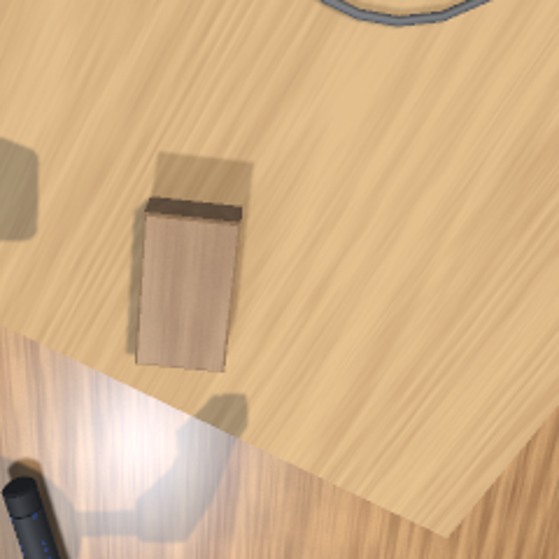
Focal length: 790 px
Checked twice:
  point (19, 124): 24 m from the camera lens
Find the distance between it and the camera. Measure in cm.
That 24 m doesn't fit this picture. I'd estimate 24 cm.
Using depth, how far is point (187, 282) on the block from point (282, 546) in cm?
~12.5 cm
